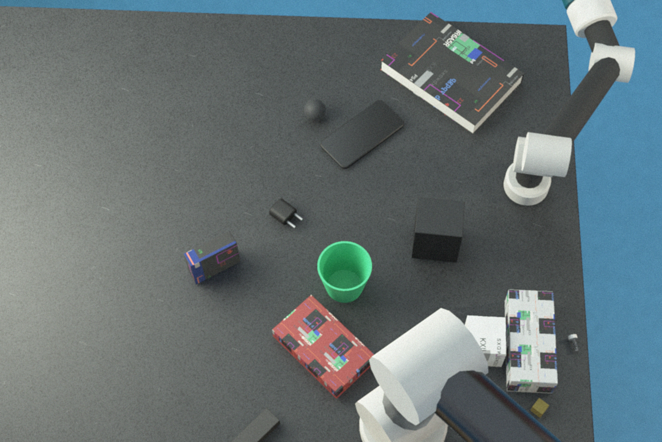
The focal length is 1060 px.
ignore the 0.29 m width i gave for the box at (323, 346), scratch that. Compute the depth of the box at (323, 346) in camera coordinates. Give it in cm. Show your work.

Physical size: about 9.1 cm
Endpoints: (303, 365), (343, 325)
Apparent size = sqrt((343 - 303)^2 + (365 - 325)^2) = 57 px
Distance = focal length * physical size / apparent size = 1060 * 9.1 / 57 = 169.2 cm
